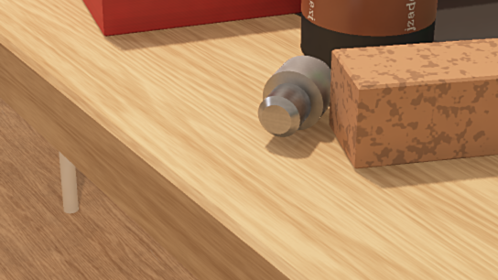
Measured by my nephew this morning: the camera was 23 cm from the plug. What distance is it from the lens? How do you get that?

Depth ≈ 23.0 cm (as stated)
There's nothing to calculate: the depth is 23.0 cm.
